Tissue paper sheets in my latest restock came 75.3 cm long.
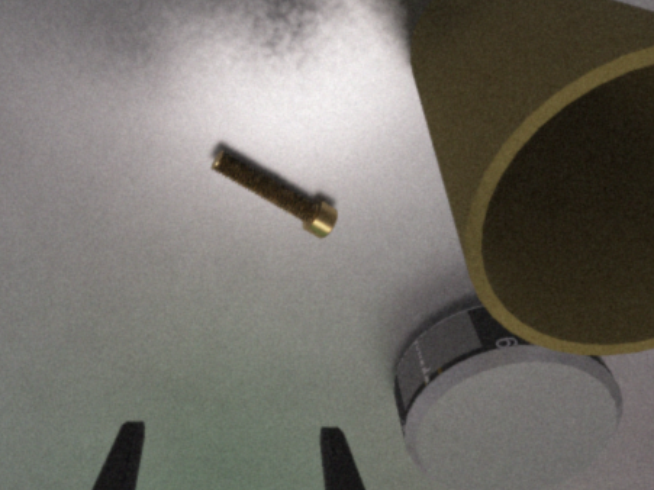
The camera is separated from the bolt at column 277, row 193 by 23.7 cm.
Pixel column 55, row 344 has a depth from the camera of 27.7 cm.
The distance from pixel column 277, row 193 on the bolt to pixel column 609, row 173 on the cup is 10.4 cm.
